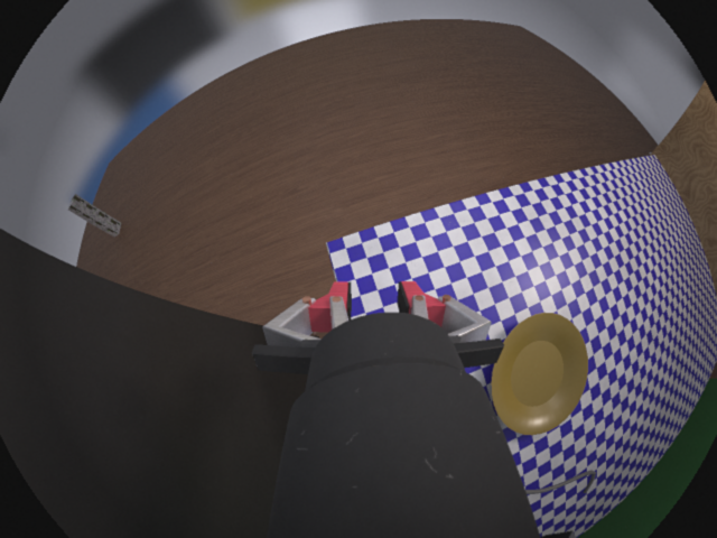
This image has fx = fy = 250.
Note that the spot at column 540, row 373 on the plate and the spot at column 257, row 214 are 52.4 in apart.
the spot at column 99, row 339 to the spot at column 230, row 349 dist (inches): 10.1
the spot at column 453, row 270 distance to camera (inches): 8.9
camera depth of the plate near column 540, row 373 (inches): 6.9
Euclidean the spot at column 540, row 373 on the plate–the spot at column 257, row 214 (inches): 52.4
